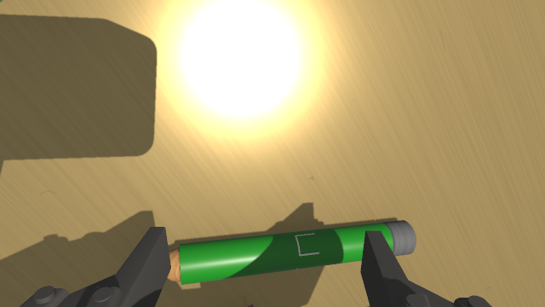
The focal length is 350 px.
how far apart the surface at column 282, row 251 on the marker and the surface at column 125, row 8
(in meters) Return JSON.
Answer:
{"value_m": 0.111}
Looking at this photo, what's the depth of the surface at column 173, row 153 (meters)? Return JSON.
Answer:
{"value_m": 0.142}
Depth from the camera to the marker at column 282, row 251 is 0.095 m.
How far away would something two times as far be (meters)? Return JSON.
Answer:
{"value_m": 0.19}
